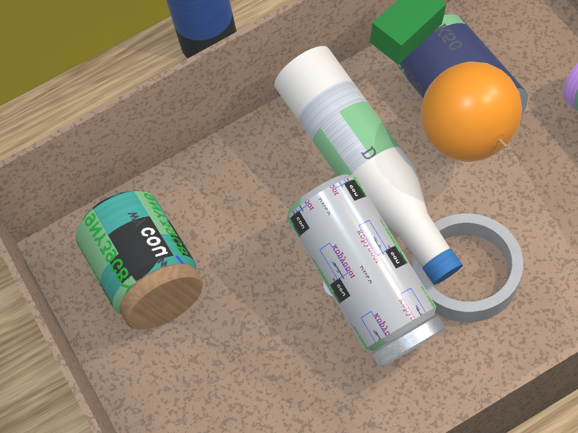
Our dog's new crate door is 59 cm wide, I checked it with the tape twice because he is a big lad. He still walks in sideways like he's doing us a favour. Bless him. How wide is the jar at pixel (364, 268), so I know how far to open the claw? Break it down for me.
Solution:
Distance from the camera ≈ 86.6 cm
Edge pixels: (328, 289), (399, 247)
Span in the image = √((399 − 328)² + (289 − 247)²) = 82 px
Focal length ≈ 1050 px
Real span = distance from the camera × span in the image ÷ focal length = 86.6 × 82 ÷ 1050 = 6.8 cm
